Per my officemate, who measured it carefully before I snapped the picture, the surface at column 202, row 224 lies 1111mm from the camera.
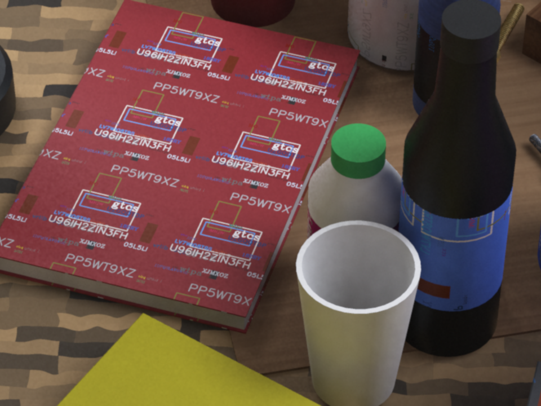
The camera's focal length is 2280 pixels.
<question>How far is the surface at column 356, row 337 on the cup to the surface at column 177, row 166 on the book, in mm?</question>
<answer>179</answer>
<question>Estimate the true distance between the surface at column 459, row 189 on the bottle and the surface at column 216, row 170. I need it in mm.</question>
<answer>184</answer>
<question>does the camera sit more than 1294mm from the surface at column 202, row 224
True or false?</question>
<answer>false</answer>
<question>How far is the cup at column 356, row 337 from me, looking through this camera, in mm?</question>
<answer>1000</answer>
